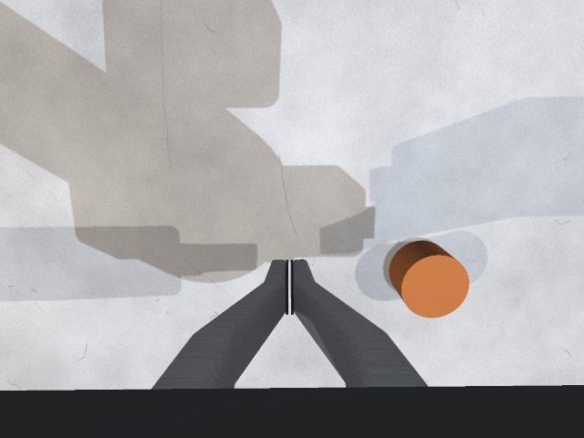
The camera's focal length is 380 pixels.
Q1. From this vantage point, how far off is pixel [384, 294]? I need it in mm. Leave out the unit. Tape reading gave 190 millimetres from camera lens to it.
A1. 190

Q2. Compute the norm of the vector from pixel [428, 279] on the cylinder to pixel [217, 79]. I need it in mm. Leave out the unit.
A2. 126

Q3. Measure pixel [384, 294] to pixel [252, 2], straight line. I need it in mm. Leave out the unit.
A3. 145

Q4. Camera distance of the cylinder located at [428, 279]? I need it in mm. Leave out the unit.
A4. 166

